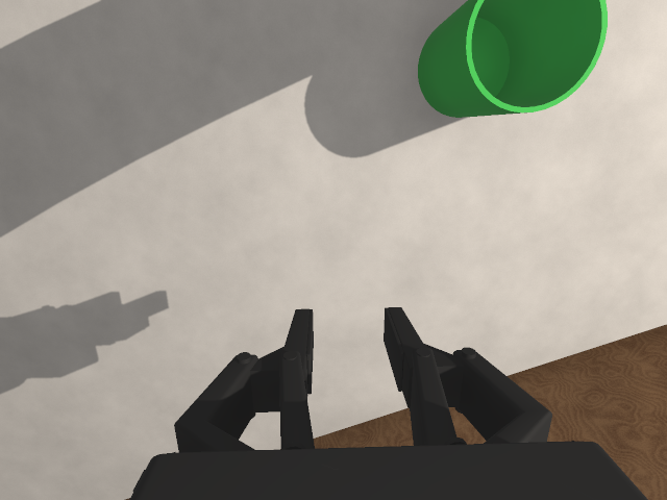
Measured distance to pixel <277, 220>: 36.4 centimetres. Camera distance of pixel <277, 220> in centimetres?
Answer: 36.4 centimetres from the camera.
